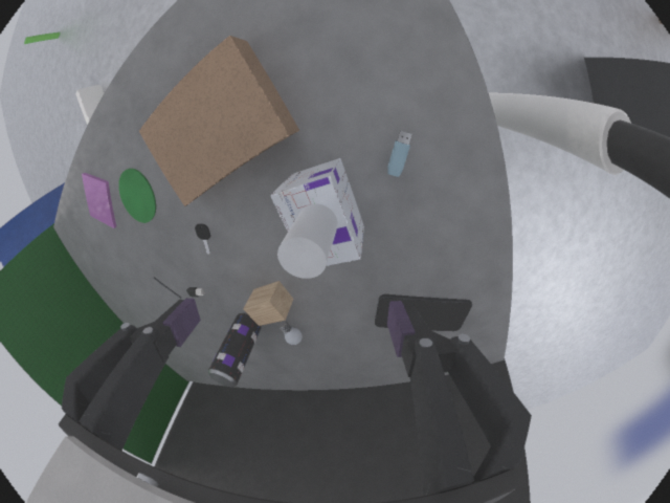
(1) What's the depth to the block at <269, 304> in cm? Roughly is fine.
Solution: 34 cm.
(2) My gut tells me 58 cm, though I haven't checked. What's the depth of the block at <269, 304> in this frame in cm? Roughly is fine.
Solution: 34 cm.
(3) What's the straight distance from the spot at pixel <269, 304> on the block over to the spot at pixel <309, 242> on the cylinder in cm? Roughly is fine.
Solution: 20 cm.
